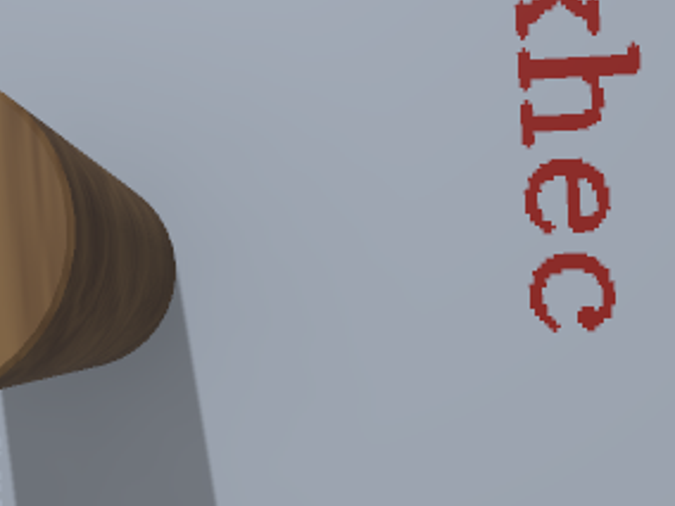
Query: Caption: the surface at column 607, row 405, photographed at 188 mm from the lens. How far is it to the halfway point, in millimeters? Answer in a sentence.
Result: Going by the figure you gave, it's 94 mm.
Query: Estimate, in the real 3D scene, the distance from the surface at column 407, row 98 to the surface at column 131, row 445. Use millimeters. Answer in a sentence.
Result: It comes to 72 mm.
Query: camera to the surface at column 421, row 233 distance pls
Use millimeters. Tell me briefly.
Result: Depth: 189 mm.
